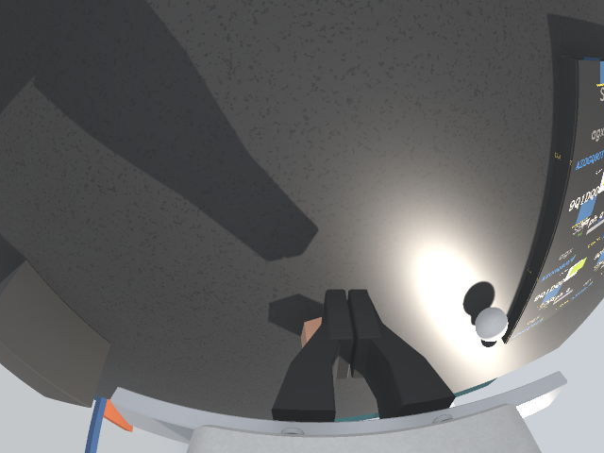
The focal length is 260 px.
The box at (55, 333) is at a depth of 10 centimetres.
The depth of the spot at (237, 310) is 12.2 centimetres.
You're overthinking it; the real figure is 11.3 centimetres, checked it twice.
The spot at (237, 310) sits 11.3 centimetres from the camera.
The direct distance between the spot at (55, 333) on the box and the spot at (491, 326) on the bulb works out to 25.1 centimetres.
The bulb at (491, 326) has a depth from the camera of 12.2 centimetres.
